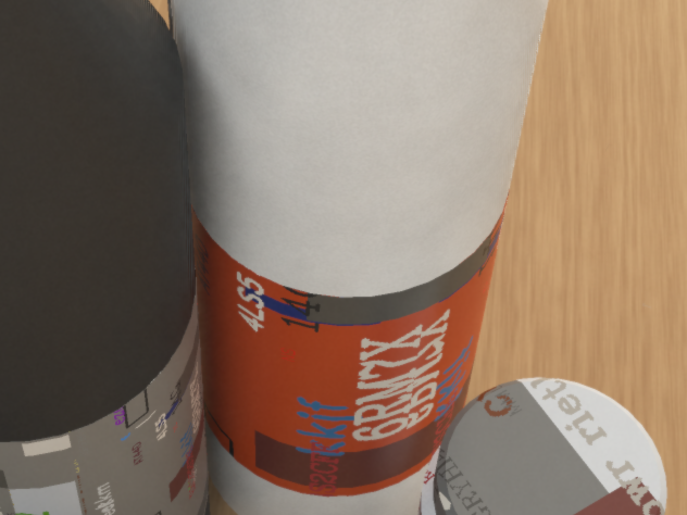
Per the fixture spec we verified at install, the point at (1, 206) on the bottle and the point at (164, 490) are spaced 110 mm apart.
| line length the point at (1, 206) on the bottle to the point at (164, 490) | 110 mm |
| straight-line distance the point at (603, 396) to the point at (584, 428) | 9 mm |
